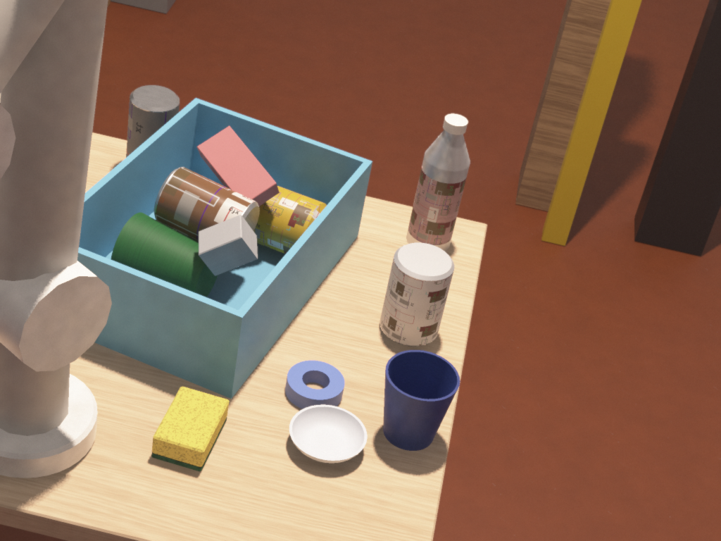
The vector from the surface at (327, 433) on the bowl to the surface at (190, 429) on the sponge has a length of 0.16 m.
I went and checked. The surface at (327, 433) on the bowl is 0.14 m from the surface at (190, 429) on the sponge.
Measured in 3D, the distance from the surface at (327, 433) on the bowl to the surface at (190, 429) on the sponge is 0.14 m.
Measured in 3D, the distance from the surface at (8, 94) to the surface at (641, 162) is 2.375 m.
